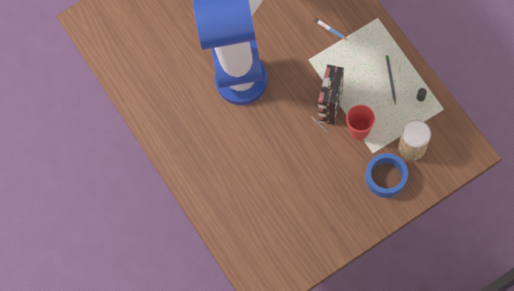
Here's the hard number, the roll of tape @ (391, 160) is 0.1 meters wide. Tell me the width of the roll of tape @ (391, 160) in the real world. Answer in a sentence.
Width-wise, the roll of tape @ (391, 160) comes in at 0.1 meters.
